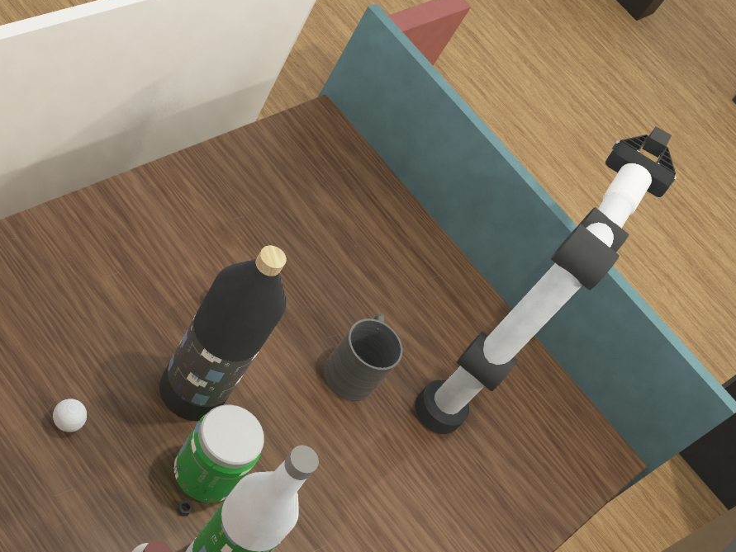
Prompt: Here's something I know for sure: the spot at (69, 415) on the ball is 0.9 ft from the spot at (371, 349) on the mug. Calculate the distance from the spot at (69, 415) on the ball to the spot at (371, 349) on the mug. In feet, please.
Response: Taking depth into account, the spot at (69, 415) on the ball and the spot at (371, 349) on the mug are 0.9 ft apart.

